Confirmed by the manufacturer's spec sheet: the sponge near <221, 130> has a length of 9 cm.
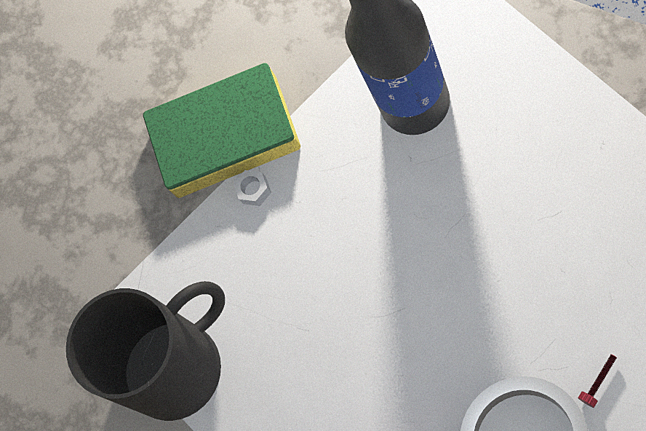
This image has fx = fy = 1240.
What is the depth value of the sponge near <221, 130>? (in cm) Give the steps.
Real size = 9.0 cm (from the question)
Edge pixels: (155, 157), (285, 104)
Size in pixels = √((285 - 155)² + (157 - 104)²) = 140 px
Depth = focal length · real size / size in pixels = 1240 · 9.0 / 140 = 79.7 cm
